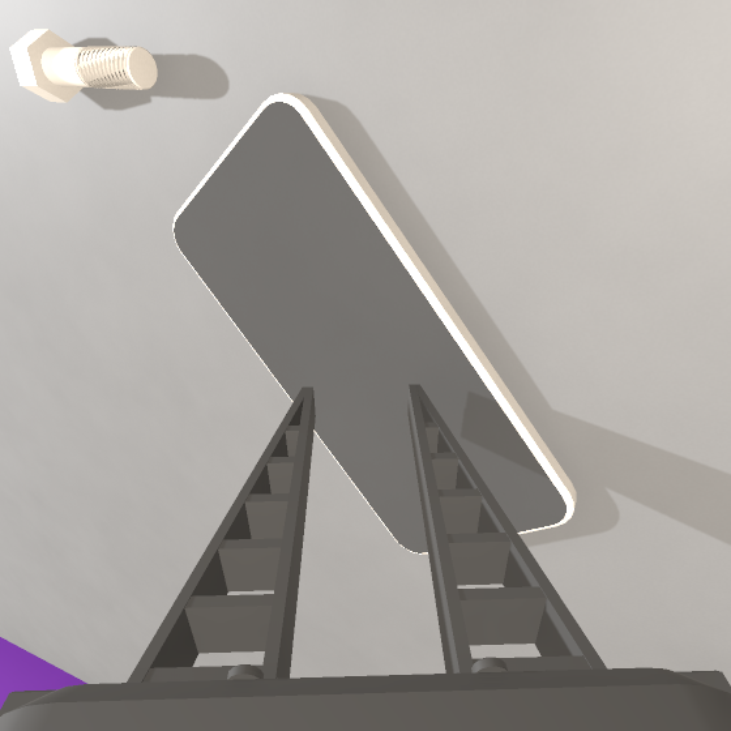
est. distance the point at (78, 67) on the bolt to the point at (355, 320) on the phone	12 cm
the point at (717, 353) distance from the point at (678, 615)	10 cm
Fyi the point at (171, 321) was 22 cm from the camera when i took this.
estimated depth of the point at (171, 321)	22 cm
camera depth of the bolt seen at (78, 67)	16 cm
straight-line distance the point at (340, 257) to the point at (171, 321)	10 cm
